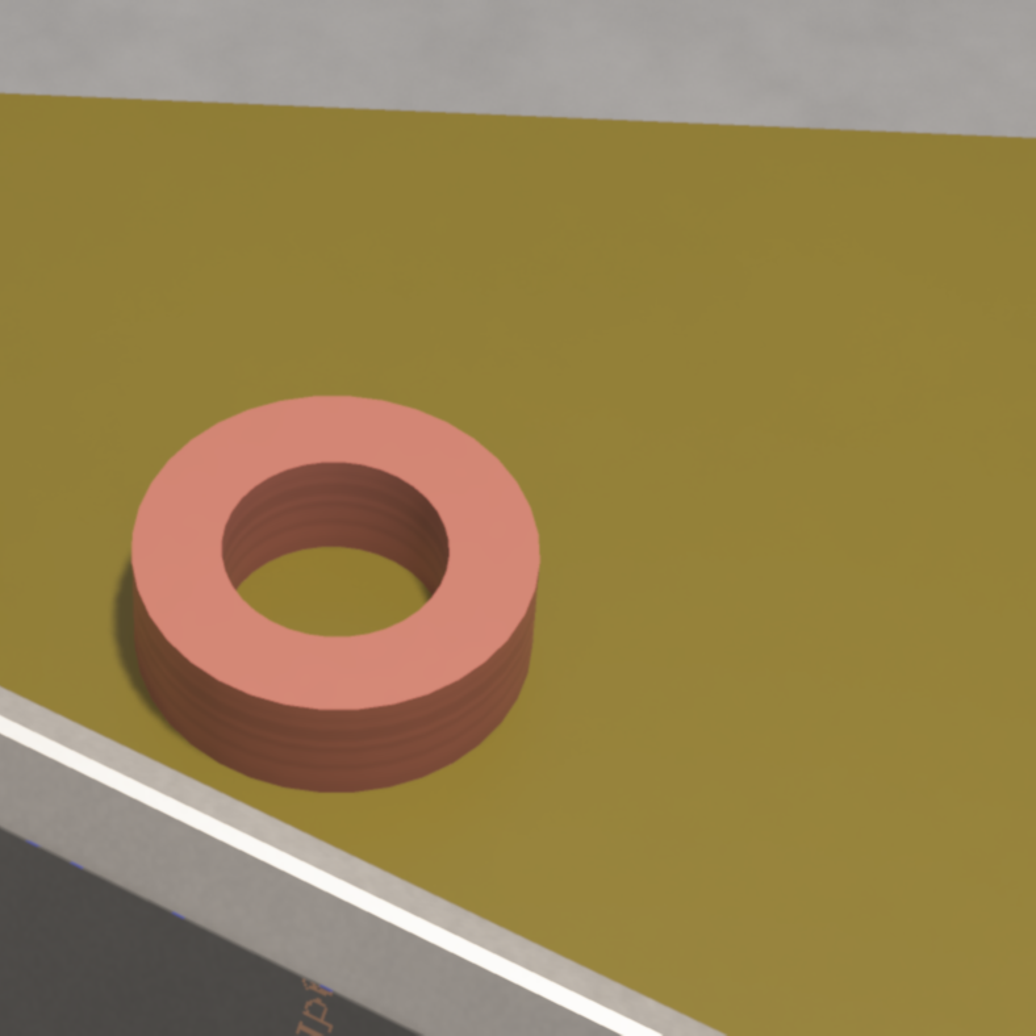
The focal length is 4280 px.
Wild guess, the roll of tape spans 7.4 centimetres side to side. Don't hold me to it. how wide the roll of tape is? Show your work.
Distance from the camera ≈ 59.4 cm
Endpoints: (133, 594), (535, 594)
Size in the image = 535 − 133 = 402 px
True size = distance from the camera × size in the image ÷ focal length = 59.4 × 402 ÷ 4280 = 5.6 cm
